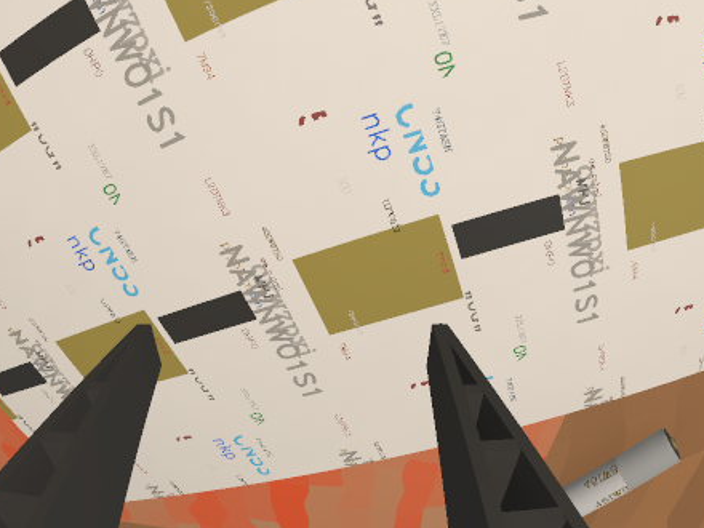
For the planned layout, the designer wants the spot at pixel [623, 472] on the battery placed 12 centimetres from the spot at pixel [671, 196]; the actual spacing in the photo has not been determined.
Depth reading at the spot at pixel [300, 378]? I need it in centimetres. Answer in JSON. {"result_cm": 15.2}
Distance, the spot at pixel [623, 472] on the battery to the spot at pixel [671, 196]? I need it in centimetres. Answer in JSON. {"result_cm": 10.3}
